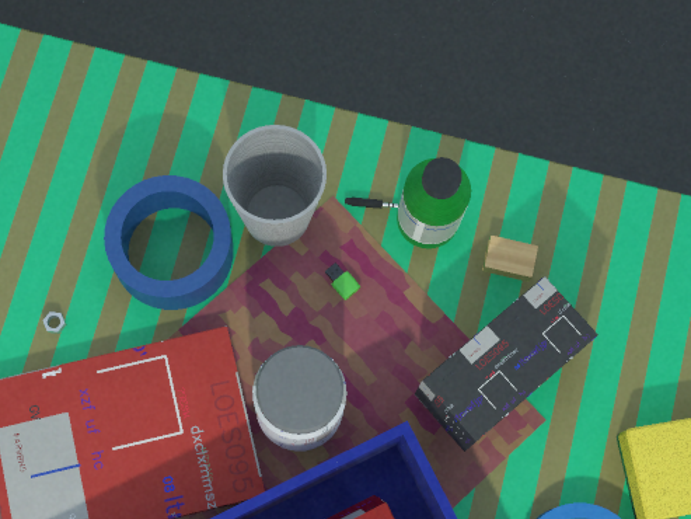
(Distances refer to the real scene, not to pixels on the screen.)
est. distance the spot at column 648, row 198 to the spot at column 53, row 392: 53 cm
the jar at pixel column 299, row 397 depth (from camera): 95 cm
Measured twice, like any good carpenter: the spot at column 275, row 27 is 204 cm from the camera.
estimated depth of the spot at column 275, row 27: 204 cm
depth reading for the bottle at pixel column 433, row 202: 100 cm
